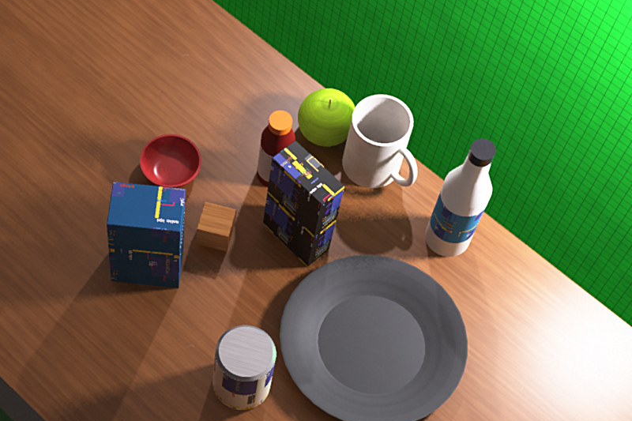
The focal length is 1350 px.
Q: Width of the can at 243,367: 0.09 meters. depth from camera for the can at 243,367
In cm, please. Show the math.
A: Actual size = 9.0 cm (given)
Endpoints: (214, 365), (273, 370)
Size in pixels = √((273 − 214)² + (370 − 365)²) = 59 px
Distance = focal length × actual size / size in pixels = 1350 × 9.0 / 59 = 205.9 cm
